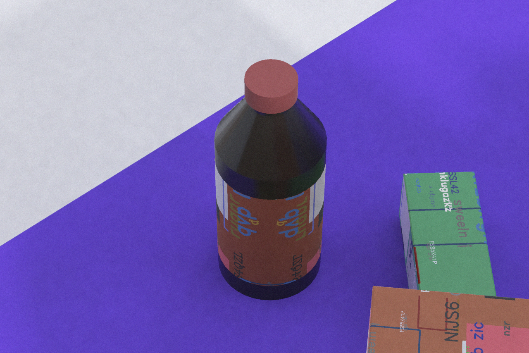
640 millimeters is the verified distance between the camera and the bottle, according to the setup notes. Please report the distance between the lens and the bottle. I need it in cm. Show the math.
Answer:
Depth = 64.0 cm (as stated)
There's nothing to calculate: the depth is 64.0 cm.
